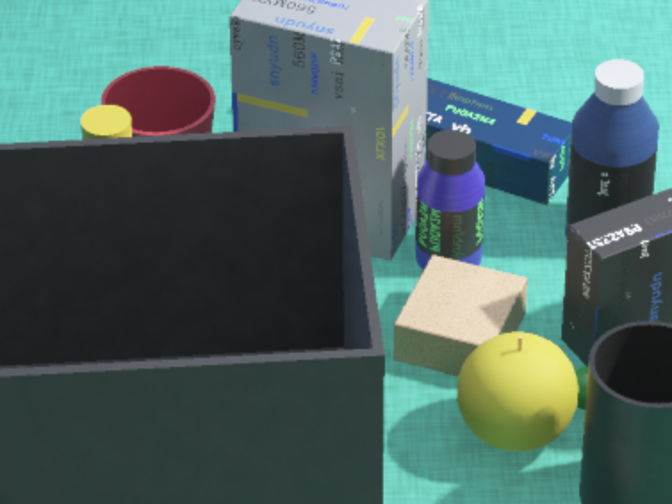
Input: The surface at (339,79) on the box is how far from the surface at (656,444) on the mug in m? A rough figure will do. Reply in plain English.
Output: Around 0.3 m, point to point.
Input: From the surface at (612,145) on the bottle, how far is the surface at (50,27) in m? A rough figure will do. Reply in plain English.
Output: ~0.5 m
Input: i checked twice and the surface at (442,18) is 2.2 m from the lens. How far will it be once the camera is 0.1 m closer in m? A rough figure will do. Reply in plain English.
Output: That would be 2.1 m.
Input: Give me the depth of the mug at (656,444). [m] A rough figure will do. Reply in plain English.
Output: That's 1.7 m.
